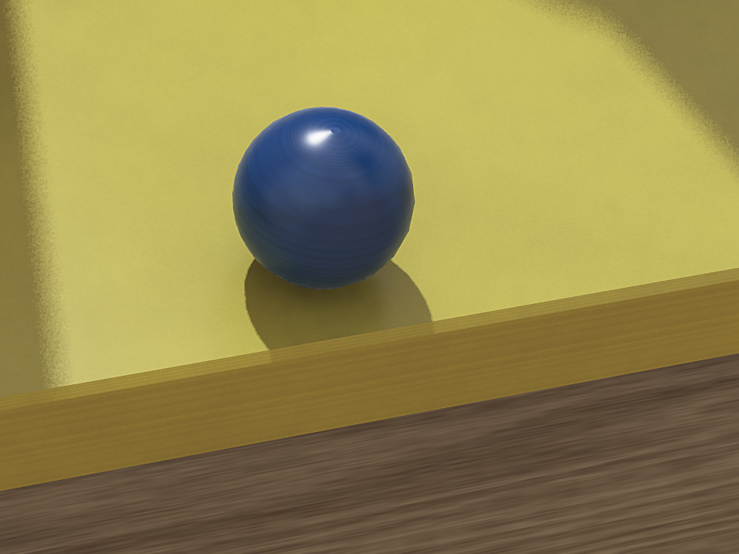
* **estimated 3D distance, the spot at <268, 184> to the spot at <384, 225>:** 2.6 cm.
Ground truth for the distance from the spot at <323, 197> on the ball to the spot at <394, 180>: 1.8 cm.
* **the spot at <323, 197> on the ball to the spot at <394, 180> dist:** 1.8 cm.
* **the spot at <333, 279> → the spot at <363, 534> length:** 124.7 cm.
